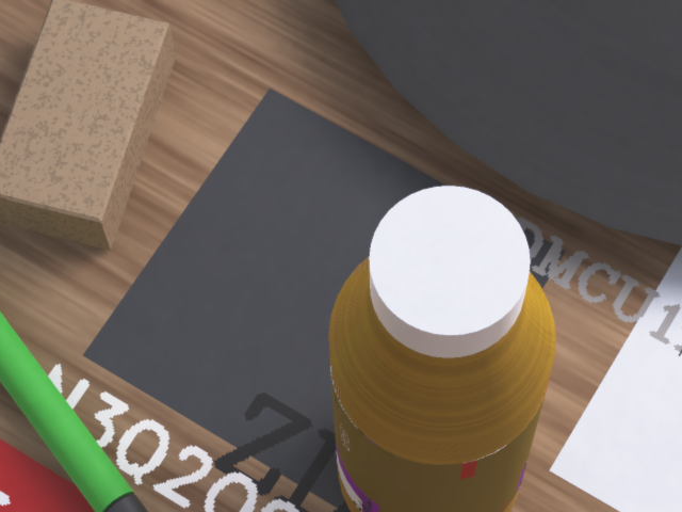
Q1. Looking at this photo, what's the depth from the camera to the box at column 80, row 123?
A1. 501 millimetres.

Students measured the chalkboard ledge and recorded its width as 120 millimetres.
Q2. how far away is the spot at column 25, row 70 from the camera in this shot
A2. 530 millimetres.

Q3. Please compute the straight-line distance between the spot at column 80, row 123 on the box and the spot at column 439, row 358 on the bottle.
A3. 170 millimetres.

